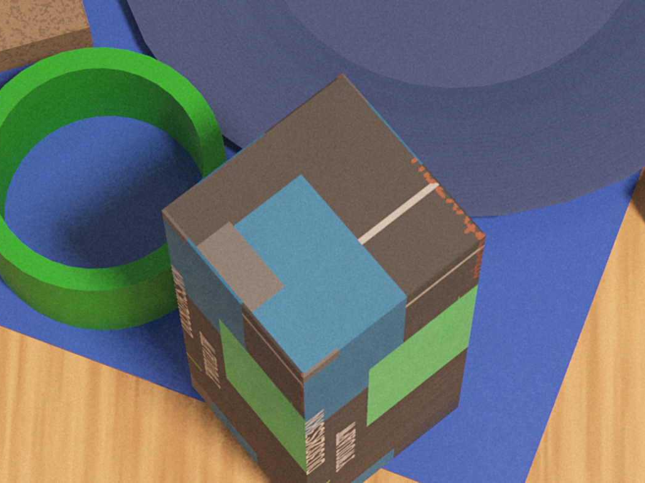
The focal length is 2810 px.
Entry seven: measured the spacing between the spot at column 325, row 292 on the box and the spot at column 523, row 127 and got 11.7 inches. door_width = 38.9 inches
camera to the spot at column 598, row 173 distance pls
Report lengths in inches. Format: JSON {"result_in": 51.5}
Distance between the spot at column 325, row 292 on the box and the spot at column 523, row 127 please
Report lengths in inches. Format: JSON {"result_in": 11.7}
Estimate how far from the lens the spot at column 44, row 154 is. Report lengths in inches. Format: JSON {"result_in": 52.5}
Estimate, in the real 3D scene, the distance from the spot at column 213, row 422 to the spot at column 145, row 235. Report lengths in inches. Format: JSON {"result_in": 3.8}
